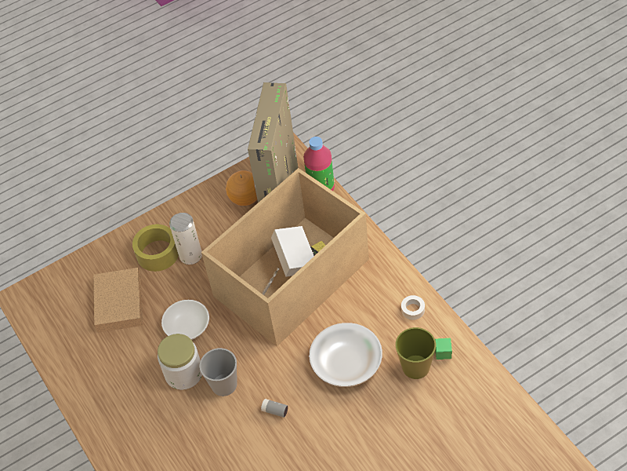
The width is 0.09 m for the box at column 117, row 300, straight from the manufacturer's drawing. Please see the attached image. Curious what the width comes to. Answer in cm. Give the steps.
Physical size = 9.0 cm (given)
So the width is 9.0 cm.
